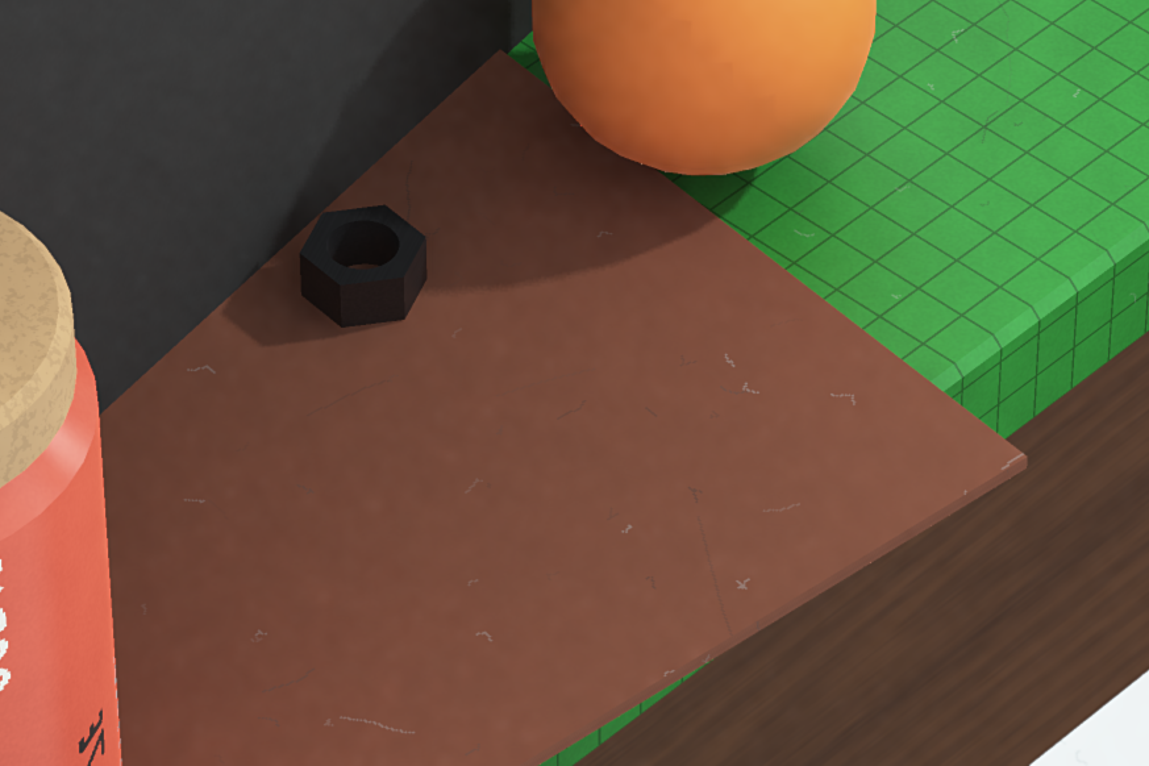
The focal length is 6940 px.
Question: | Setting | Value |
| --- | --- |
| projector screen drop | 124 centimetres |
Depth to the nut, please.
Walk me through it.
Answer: Actual span ≈ 2.2 cm
Edge pixels: (300, 266), (425, 266)
Span in pixels = 425 - 300 = 125 px
Distance from the camera = focal length * actual span / span in pixels = 6940 * 2.2 / 125 = 122.1 cm
